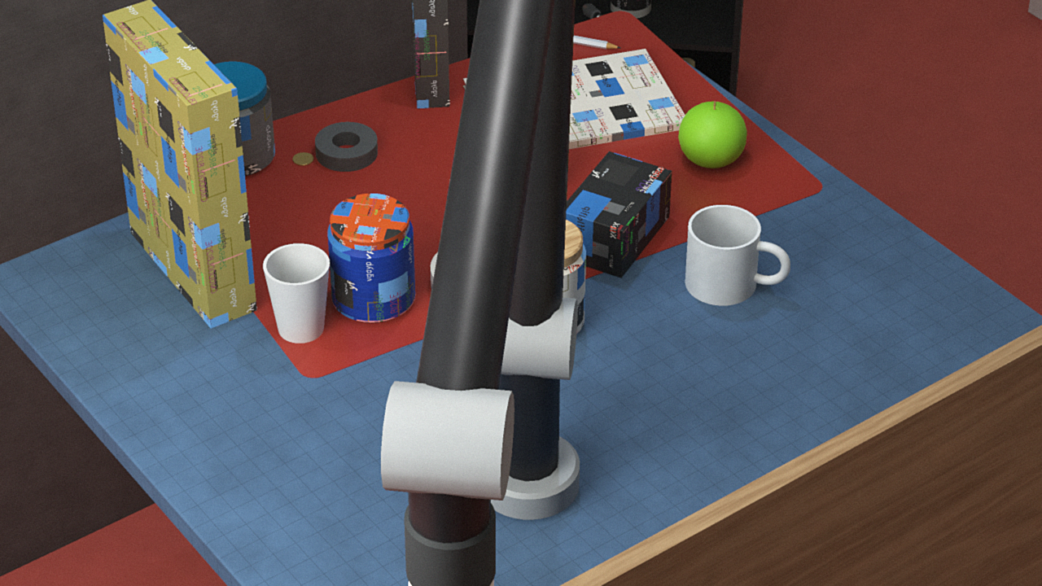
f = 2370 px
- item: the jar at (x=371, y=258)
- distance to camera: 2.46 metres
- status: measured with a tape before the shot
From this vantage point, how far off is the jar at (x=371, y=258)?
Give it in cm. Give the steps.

Distance from the camera ≈ 246.0 cm (as stated)
No estimate is needed, so the answer is 246.0 cm.
